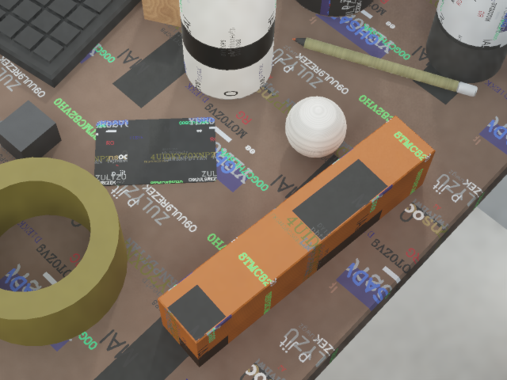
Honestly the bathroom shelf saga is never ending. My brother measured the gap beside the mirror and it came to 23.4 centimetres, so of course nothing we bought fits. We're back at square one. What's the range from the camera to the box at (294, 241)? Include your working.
Actual size ≈ 20.6 cm
Endpoints: (173, 336), (418, 136)
Size in the image = √((418 − 173)² + (336 − 136)²) = 316 px
Focal length ≈ 870 px
Distance = focal length × actual size ÷ size in the image = 870 × 20.6 ÷ 316 = 56.7 cm
